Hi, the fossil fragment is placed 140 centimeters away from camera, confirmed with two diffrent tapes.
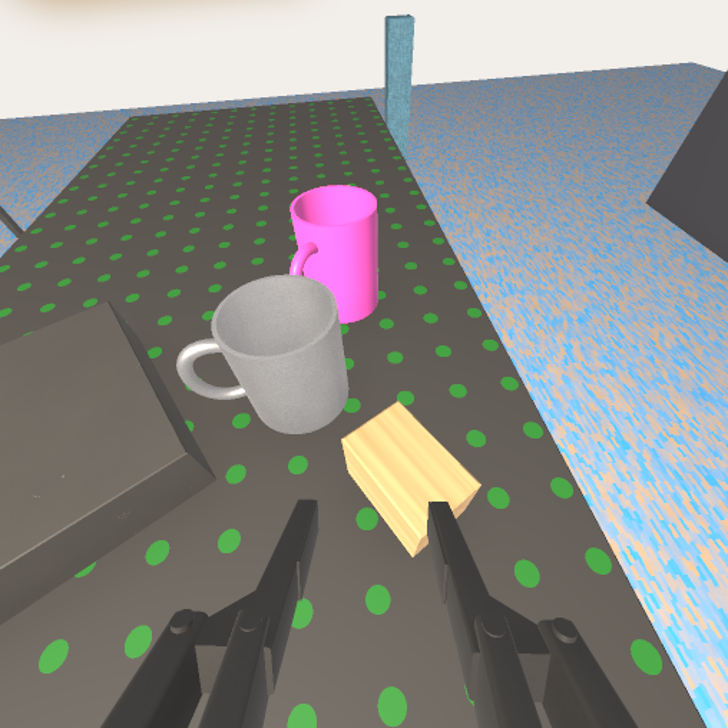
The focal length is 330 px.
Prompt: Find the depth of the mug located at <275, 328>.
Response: Roughly 28 centimeters

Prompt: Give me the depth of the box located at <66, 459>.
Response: Roughly 20.8 centimeters

